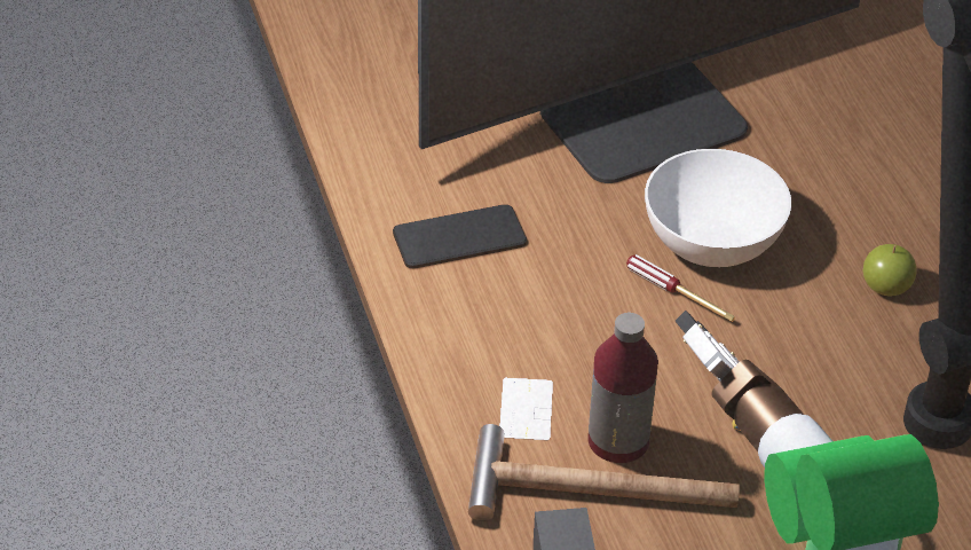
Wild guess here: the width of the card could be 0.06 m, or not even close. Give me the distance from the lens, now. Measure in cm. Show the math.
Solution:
Actual size ~ 5.2 cm
Opposite edges: (502, 407), (550, 410)
Size in pixels = sqrt((550 - 502)**2 + (410 - 407)**2) = 48 px
Focal length ~ 2140 px
Depth = focal length * actual size / size in pixels = 2140 * 5.2 / 48 = 231.8 cm
